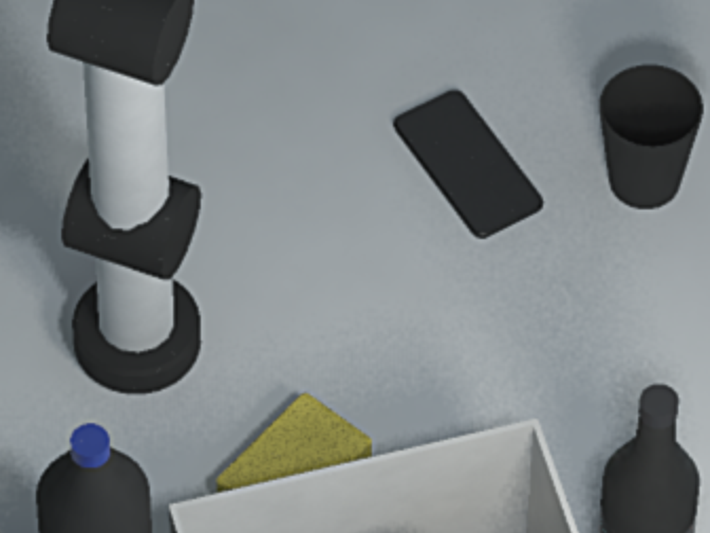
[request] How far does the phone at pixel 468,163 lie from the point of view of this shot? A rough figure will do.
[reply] 4.6 m.
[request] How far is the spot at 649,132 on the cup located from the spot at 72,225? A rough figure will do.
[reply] 0.6 m.
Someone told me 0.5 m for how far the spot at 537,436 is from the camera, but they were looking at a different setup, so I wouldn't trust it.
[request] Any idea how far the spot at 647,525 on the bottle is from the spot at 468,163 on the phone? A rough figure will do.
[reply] 0.5 m.
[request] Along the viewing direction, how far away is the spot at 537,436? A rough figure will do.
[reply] 4.3 m.
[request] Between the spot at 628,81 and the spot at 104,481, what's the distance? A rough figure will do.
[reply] 0.7 m.
